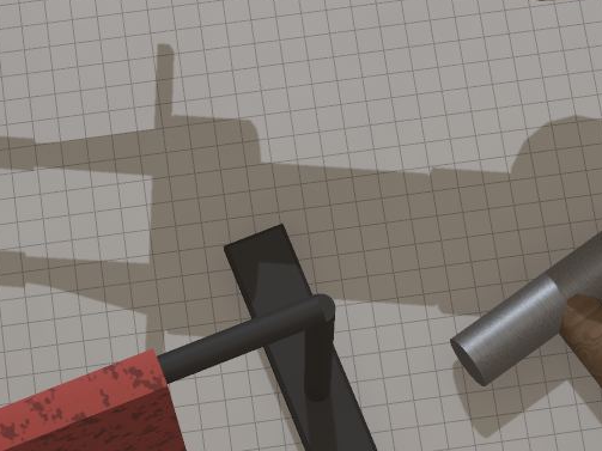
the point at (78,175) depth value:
43 inches
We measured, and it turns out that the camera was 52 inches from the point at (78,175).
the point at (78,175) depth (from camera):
52 inches
